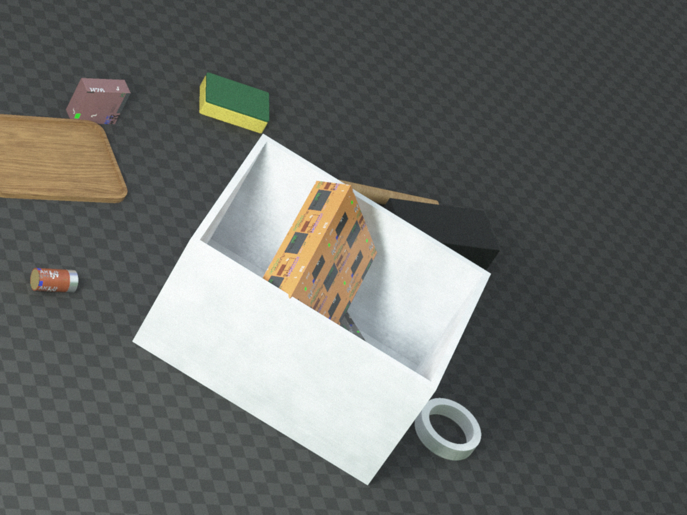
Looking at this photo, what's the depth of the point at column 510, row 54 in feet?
13.6
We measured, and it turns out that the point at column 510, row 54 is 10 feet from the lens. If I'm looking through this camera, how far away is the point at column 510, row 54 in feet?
10
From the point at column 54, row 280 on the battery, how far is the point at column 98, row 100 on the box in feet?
1
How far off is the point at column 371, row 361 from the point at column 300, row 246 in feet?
0.5
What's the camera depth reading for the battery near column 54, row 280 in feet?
7.6
